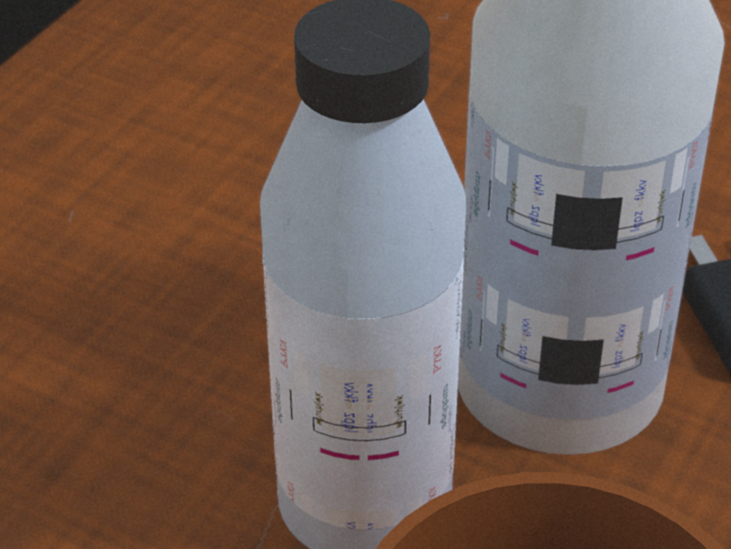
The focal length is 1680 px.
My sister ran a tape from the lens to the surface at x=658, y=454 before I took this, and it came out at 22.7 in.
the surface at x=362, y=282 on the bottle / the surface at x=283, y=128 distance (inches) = 10.3
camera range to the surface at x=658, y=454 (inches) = 22.7
